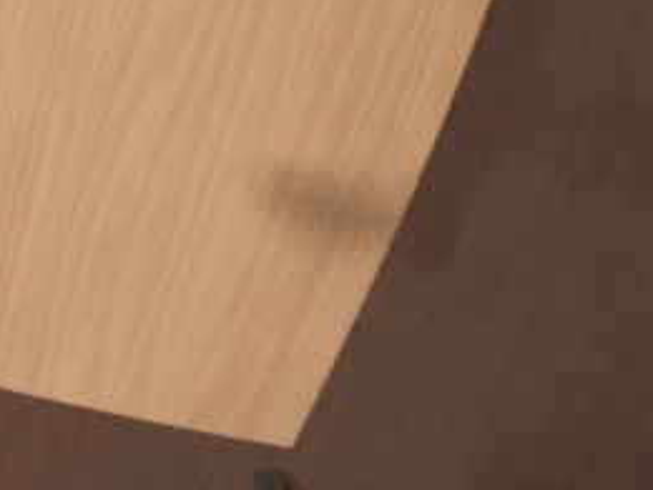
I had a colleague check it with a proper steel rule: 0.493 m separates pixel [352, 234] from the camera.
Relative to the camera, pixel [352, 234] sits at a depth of 0.493 m.
